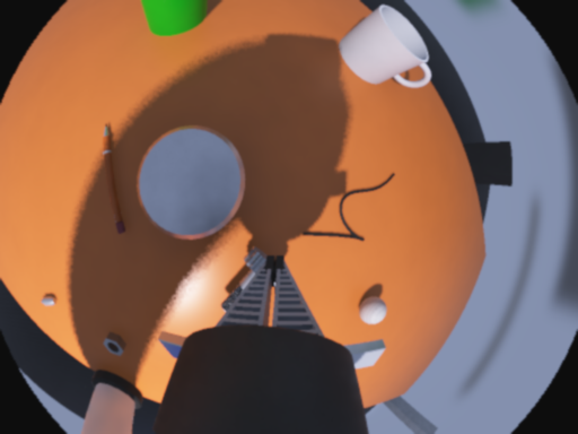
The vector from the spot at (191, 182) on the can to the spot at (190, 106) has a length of 8.2 cm.
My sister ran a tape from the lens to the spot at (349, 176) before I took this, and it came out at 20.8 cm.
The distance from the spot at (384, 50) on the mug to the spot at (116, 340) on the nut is 44.4 cm.
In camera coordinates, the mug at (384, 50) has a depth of 13.7 cm.
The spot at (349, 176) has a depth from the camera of 20.8 cm.
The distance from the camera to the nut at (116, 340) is 12.4 cm.
